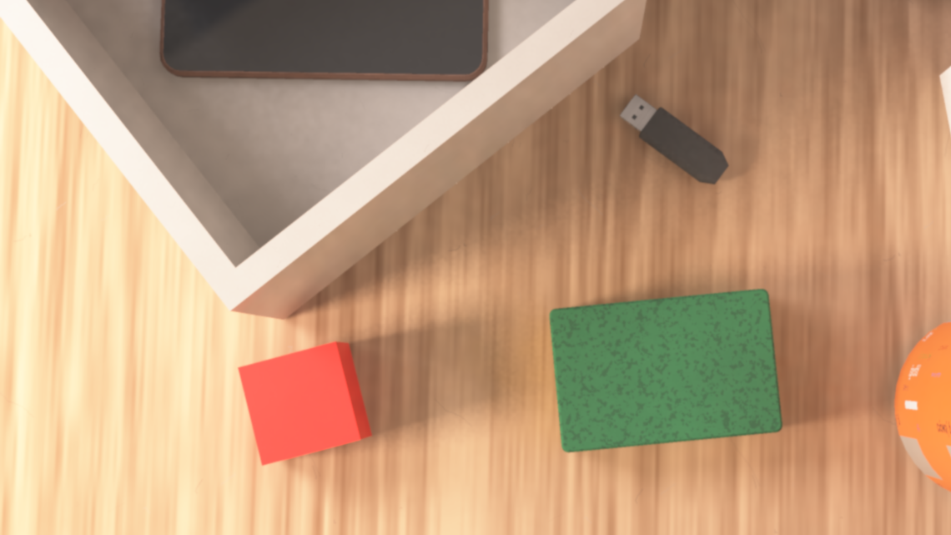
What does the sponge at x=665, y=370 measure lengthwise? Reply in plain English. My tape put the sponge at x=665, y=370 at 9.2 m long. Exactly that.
Roughly 9.2 cm. The 9.2 m figure must have the wrong number or unit.
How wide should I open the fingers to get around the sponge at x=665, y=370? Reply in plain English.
roughly 6 cm
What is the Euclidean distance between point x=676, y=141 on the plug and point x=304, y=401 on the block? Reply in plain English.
Looks like 19.5 cm.
